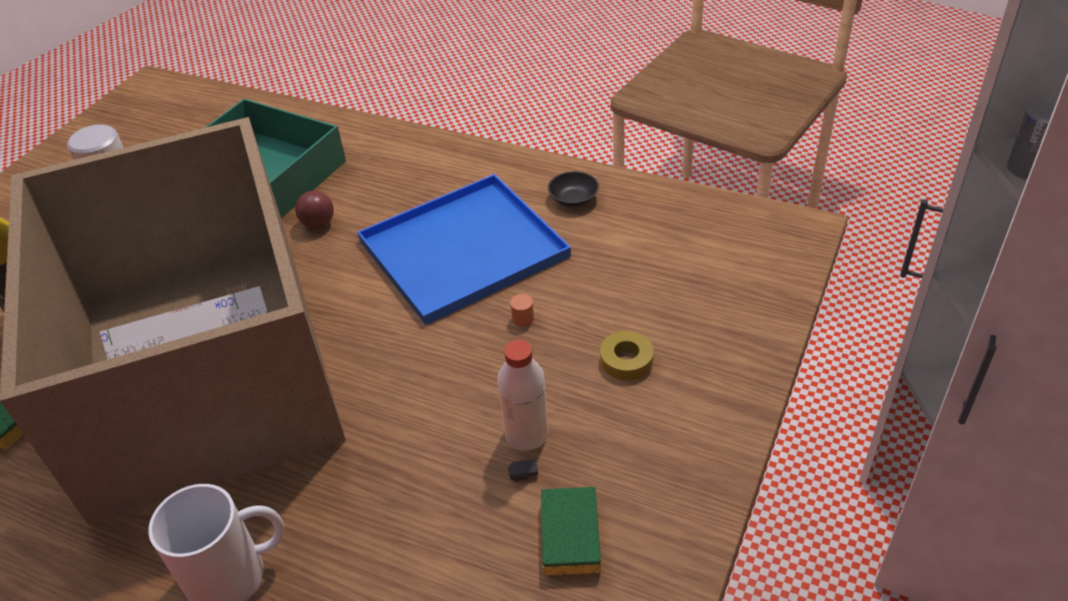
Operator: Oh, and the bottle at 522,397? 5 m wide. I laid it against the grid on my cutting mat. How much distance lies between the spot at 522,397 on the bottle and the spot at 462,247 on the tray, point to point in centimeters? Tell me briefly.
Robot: They're about 38.9cm apart.
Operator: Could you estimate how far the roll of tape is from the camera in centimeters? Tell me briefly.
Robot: Approximately 116.6cm.
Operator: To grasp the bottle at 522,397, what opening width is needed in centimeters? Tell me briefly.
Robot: Roughly 5cm. The 5 m figure must have the wrong number or unit.
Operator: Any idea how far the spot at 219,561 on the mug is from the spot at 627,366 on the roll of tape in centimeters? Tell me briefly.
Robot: roughly 51.8cm
